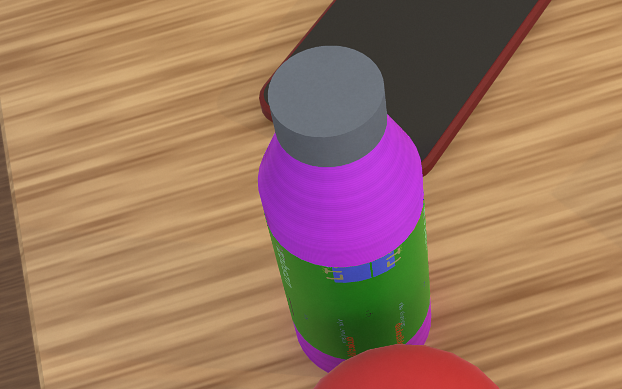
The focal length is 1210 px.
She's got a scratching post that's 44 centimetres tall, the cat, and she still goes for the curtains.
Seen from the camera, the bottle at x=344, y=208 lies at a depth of 32.2 centimetres.
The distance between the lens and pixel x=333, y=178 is 31.6 centimetres.
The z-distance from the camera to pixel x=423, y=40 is 46.6 centimetres.
